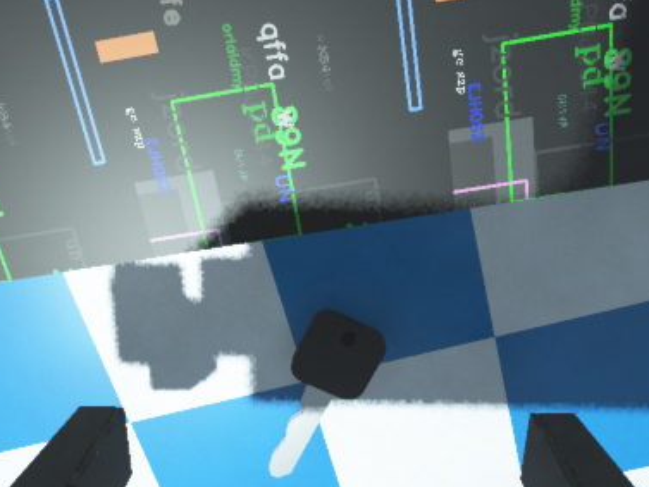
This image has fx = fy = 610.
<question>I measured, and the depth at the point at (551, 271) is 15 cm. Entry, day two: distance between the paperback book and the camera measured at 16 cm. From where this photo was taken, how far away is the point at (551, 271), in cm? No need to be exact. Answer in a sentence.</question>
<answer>You said it's 15 cm.</answer>
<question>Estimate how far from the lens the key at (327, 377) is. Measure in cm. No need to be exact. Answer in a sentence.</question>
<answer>That's 16 cm.</answer>
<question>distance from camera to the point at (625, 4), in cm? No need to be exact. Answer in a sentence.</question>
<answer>The depth is 11 cm.</answer>
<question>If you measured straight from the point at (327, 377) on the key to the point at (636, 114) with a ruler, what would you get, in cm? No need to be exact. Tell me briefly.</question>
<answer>Straight line: 9 cm.</answer>
